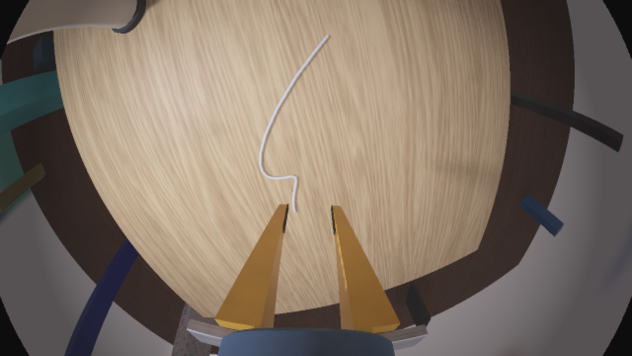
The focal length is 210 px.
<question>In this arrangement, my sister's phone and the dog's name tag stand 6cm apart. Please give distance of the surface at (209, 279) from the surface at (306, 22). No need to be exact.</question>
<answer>68cm</answer>
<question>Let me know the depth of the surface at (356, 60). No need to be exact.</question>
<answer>31cm</answer>
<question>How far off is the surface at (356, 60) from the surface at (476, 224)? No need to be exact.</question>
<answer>65cm</answer>
